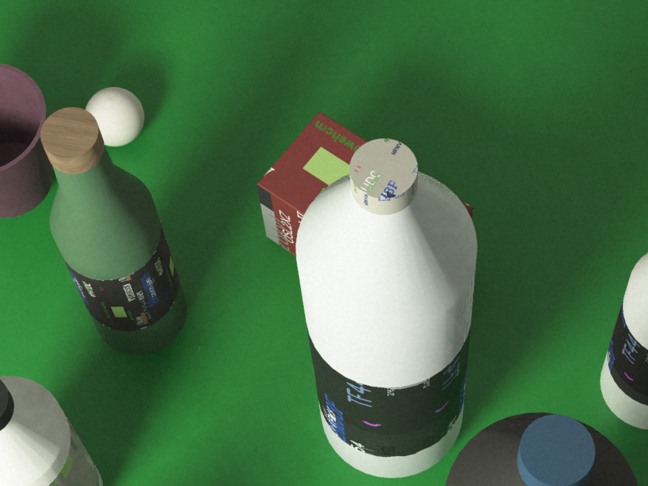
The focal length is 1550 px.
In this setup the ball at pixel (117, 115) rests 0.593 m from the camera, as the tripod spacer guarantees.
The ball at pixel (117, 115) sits 0.593 m from the camera.
